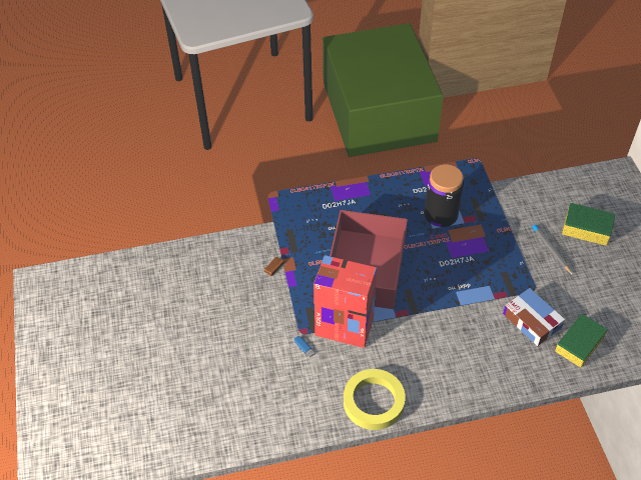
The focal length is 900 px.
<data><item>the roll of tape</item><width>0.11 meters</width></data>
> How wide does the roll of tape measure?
0.11 meters.
